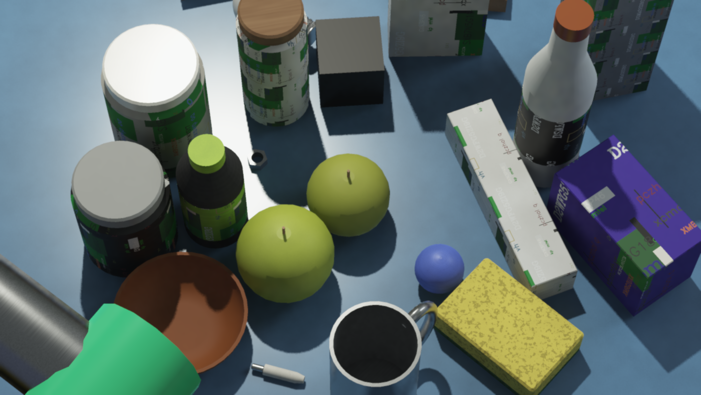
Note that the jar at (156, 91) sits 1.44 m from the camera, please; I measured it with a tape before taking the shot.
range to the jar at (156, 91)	1.44 m.
